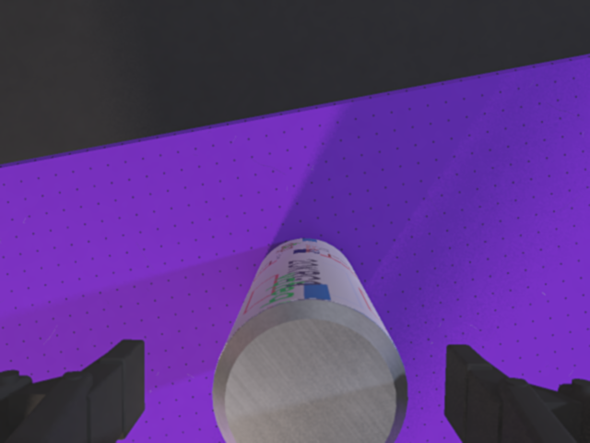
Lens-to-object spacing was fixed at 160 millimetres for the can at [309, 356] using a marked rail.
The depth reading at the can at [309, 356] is 160 millimetres.
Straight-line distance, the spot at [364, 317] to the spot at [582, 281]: 230 millimetres.
